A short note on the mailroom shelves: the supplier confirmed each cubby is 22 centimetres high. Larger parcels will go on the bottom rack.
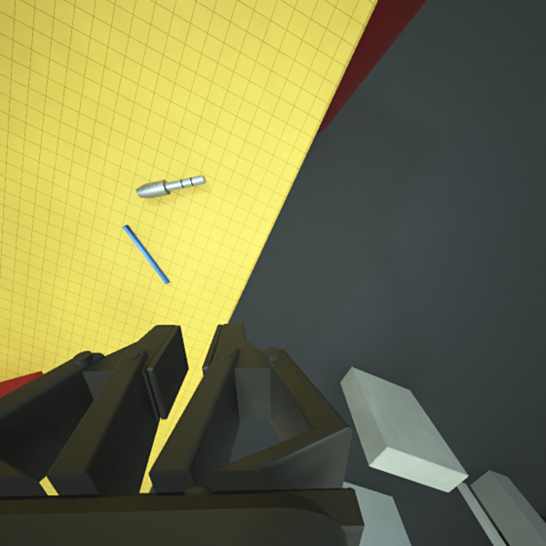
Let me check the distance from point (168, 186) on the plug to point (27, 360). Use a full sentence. As the crow flies, point (168, 186) on the plug to point (27, 360) is 24.4 centimetres.
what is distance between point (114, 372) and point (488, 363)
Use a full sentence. Measured in 3D, the distance from point (114, 372) to point (488, 363) is 168 centimetres.
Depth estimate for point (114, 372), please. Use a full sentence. In camera coordinates, point (114, 372) has a depth of 6.3 centimetres.
